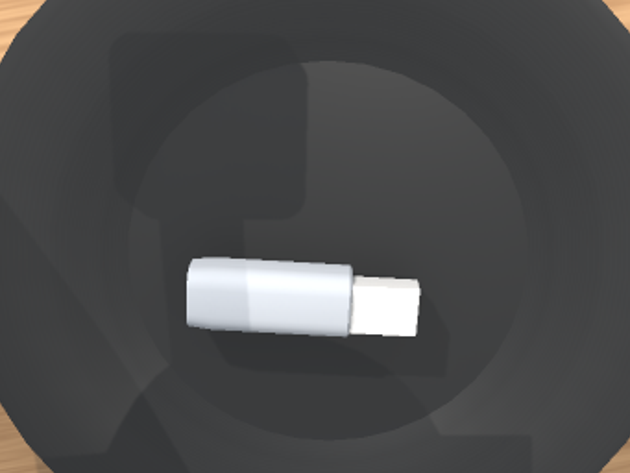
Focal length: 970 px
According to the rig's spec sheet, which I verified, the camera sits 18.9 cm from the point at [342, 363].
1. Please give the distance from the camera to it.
18.9 cm.
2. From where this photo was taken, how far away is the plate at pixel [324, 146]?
17.6 cm.
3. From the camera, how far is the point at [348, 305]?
17.3 cm.
